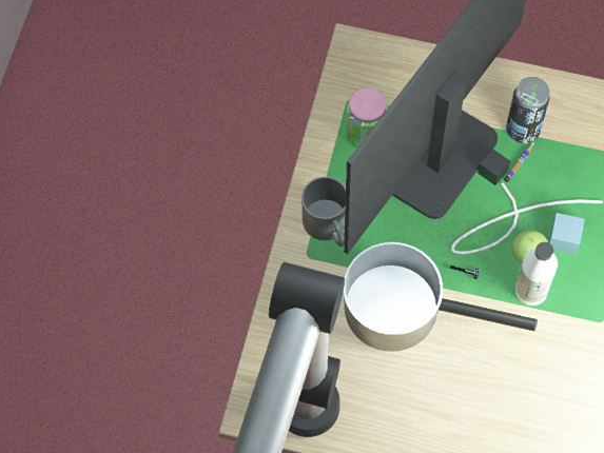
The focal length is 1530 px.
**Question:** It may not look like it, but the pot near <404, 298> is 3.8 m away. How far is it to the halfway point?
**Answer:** 1.9 m

